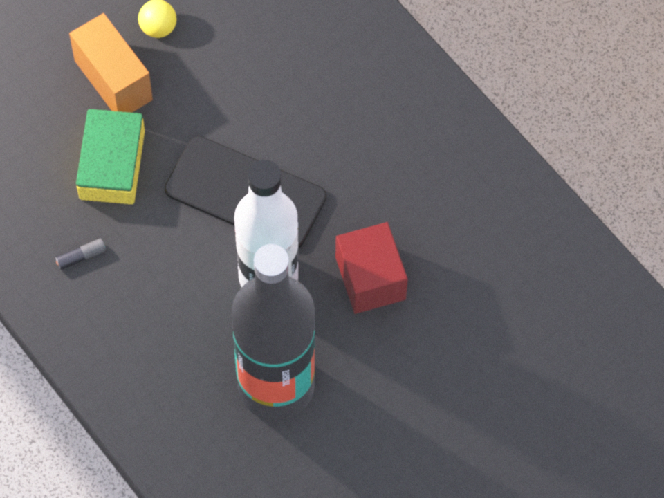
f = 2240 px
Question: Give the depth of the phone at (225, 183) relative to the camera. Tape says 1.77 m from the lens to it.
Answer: 1.77 m

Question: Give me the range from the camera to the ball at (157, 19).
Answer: 1.81 m

